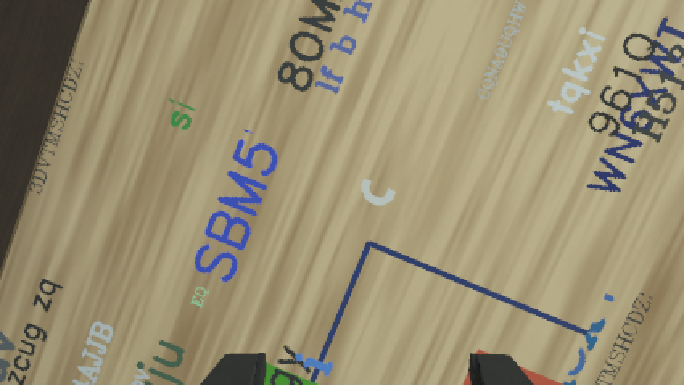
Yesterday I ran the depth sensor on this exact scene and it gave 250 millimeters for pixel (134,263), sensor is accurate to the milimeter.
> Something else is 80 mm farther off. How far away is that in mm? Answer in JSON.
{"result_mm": 330}
